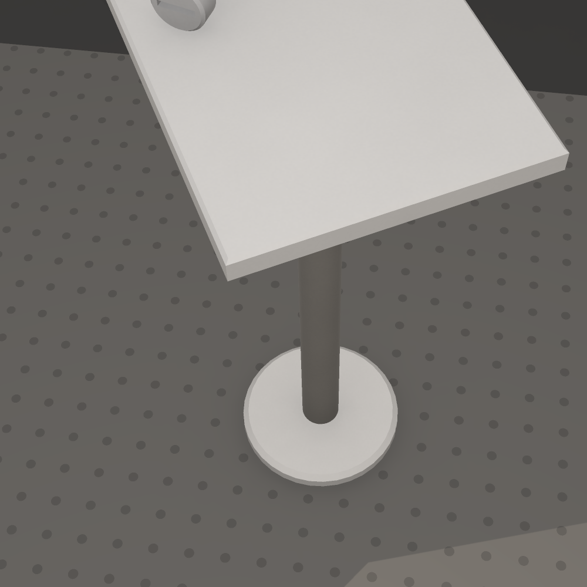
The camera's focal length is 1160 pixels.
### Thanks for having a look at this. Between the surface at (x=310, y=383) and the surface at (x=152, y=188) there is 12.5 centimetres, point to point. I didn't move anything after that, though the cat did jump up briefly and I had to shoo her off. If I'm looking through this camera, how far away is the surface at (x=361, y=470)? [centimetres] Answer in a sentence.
The depth is 37.5 centimeters.

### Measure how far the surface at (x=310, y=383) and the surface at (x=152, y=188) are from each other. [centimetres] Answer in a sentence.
It comes to 12.5 centimeters.

